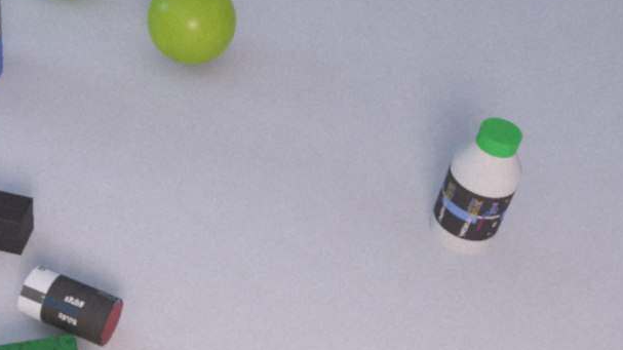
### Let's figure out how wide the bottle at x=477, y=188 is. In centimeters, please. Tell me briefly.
Just about 4.9 centimeters.

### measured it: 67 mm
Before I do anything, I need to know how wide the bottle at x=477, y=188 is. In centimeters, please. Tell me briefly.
It's 6.7 centimeters.

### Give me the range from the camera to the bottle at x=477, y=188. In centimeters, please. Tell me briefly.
That's 90.2 centimeters.

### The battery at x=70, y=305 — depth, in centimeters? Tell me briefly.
79.8 centimeters from the camera.

